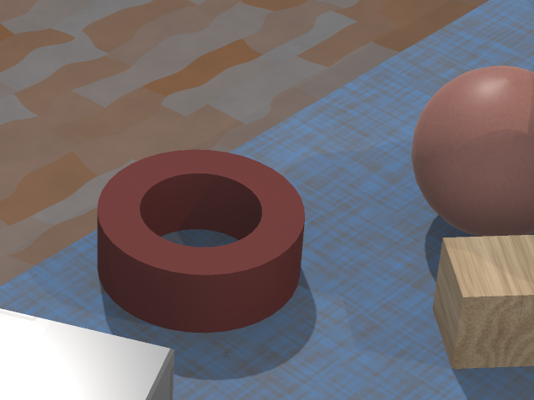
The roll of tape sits 432mm from the camera.
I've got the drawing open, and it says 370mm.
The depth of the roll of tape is 370mm.
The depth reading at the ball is 382mm.
